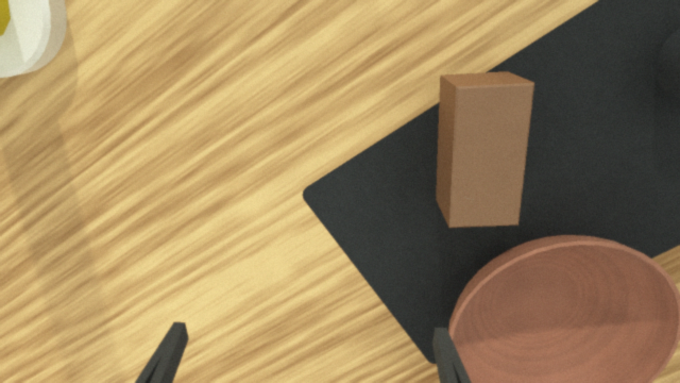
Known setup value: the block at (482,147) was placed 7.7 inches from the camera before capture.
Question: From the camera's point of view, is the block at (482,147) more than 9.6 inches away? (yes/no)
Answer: No.

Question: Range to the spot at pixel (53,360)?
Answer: 11.4 inches.

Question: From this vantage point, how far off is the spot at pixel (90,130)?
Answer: 9.1 inches.

